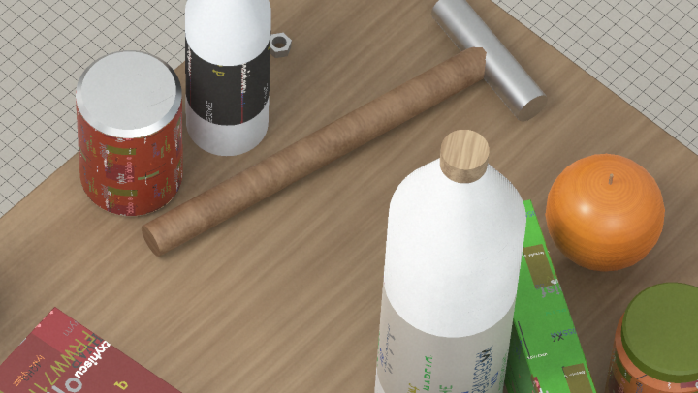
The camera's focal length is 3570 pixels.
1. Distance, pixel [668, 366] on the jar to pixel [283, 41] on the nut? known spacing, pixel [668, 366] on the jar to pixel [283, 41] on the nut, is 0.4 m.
0.4 m.
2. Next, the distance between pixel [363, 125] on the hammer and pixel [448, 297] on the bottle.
Around 0.29 m.
